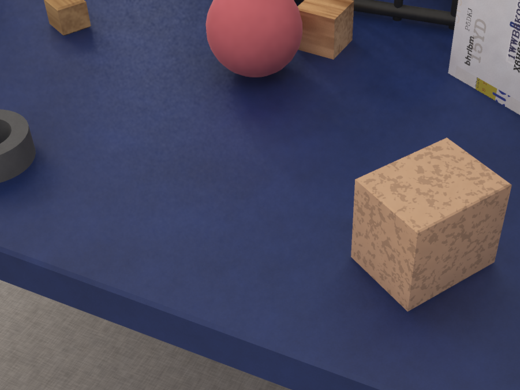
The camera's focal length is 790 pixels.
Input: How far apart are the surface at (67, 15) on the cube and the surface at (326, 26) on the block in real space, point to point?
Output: 20cm
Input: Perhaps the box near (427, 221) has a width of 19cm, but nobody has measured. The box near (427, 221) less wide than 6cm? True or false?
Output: false
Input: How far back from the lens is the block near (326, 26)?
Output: 57cm
